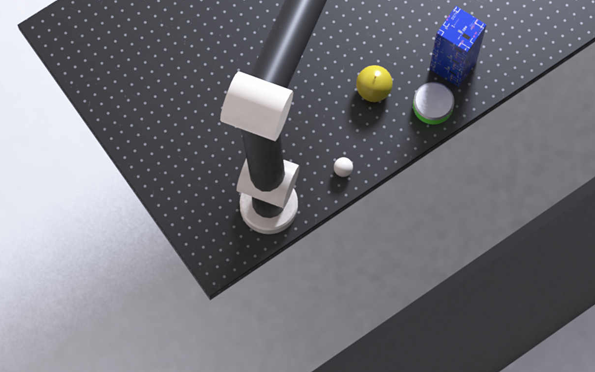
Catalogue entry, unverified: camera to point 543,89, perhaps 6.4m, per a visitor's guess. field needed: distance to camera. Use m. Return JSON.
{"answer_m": 4.98}
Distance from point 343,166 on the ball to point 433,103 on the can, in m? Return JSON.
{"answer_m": 0.24}
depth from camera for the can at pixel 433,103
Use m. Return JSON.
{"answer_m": 3.93}
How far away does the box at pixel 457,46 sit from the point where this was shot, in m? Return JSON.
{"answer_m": 3.79}
